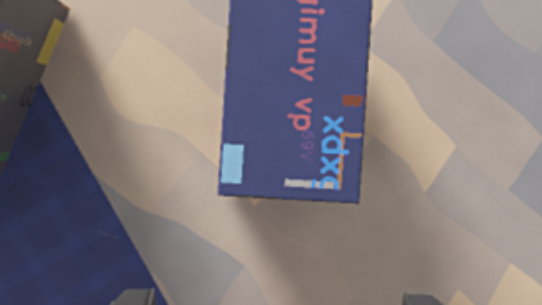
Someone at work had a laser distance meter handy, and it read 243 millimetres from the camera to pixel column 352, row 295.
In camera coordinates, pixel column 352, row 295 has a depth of 243 millimetres.
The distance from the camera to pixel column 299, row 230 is 239 millimetres.
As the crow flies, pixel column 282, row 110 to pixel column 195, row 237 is 89 millimetres.
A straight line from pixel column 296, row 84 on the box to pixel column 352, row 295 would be 112 millimetres long.
